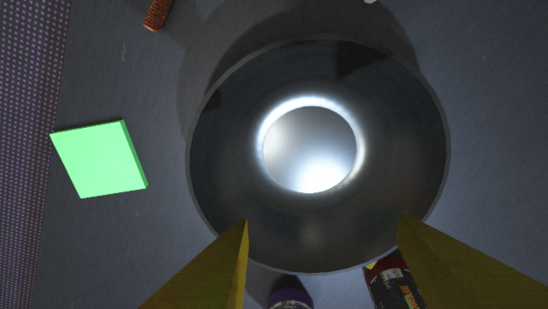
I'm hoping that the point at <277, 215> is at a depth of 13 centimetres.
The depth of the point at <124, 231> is 27 centimetres.
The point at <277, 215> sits 24.6 centimetres from the camera.
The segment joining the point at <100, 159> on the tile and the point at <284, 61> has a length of 16.8 centimetres.
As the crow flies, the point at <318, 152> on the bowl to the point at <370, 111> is 5 centimetres.
